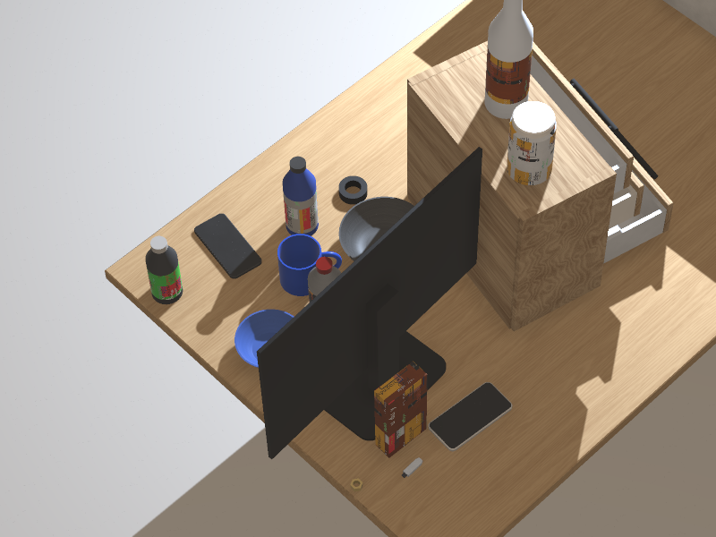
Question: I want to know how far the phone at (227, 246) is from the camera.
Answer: 370 cm

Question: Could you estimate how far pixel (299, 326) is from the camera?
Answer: 314 cm

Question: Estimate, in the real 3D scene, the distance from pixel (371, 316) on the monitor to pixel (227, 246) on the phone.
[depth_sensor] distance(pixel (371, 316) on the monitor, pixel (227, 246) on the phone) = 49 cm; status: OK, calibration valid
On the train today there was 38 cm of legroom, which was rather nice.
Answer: 49 cm

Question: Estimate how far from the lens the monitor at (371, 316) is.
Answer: 330 cm

